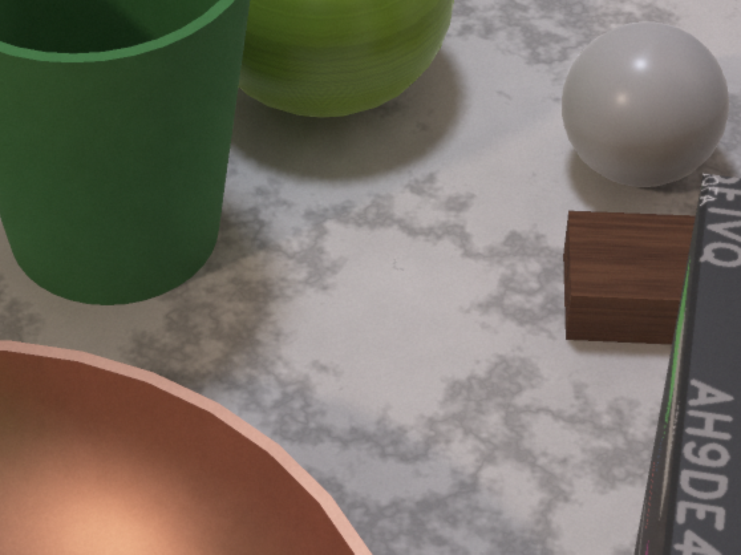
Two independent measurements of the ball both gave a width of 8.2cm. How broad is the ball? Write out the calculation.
True size ≈ 8.2 cm, as given
No estimate is needed, so the answer is 8.2 cm.
